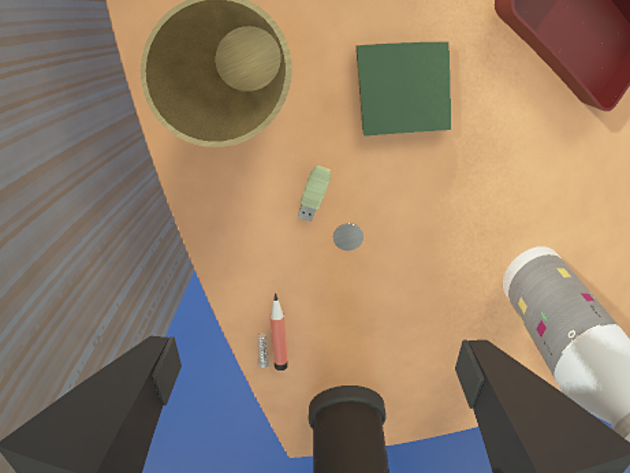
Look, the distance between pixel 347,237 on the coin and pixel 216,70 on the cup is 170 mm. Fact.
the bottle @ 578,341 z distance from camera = 241 mm
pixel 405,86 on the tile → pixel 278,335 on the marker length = 248 mm
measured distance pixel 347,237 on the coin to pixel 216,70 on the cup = 170 mm
